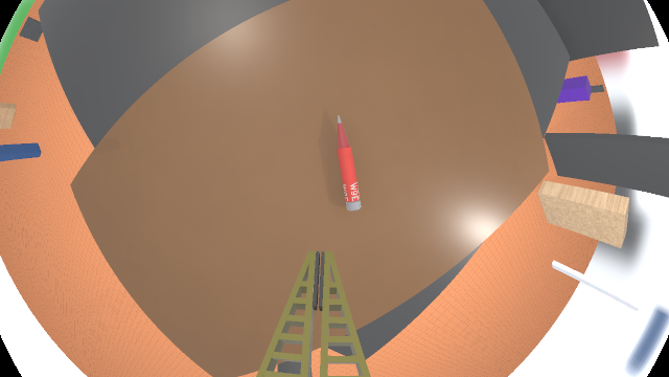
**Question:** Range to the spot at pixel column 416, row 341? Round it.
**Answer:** Its depth is about 135 centimeters.

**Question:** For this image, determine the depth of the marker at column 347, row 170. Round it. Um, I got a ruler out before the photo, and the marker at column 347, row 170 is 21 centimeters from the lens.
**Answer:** The camera is 21 centimeters from the marker at column 347, row 170.

